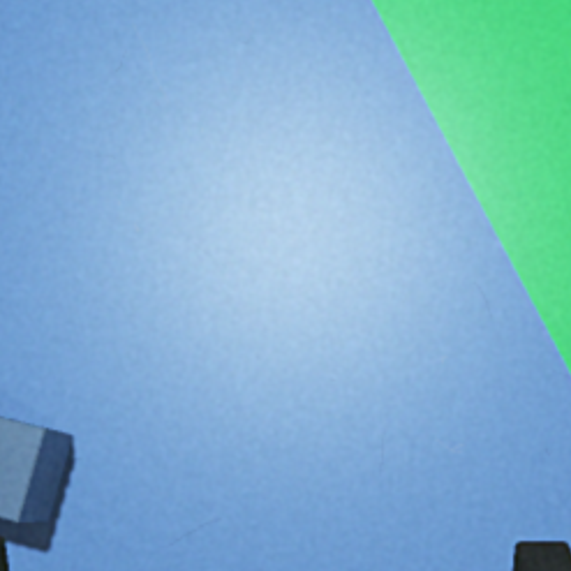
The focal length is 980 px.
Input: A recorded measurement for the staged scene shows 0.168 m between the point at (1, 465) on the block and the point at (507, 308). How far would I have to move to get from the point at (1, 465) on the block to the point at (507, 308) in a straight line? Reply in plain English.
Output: The vector from the point at (1, 465) on the block to the point at (507, 308) has a length of 0.168 m.
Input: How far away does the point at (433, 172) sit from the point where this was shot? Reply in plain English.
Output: The depth of the point at (433, 172) is 0.333 m.
